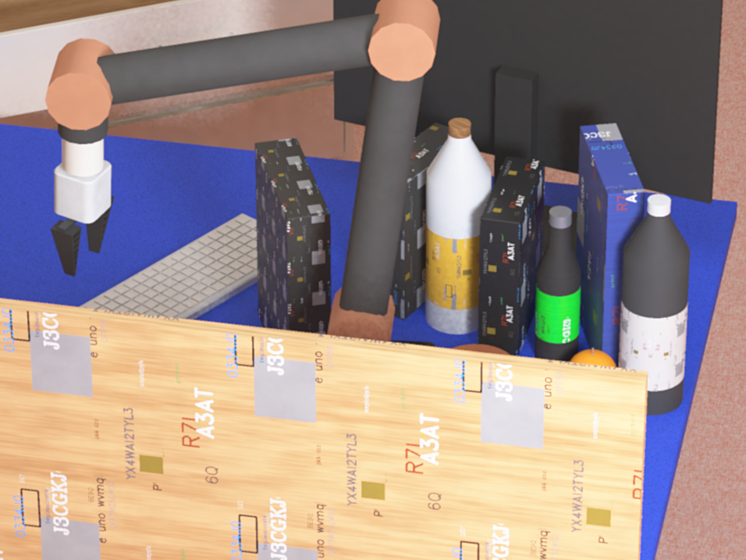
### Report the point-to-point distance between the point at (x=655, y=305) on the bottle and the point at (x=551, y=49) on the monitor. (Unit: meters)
0.47

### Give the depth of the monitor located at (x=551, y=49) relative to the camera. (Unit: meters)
5.34

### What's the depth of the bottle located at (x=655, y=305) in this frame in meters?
5.06

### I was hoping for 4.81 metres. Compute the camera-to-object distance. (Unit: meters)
5.06

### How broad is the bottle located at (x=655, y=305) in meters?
0.09

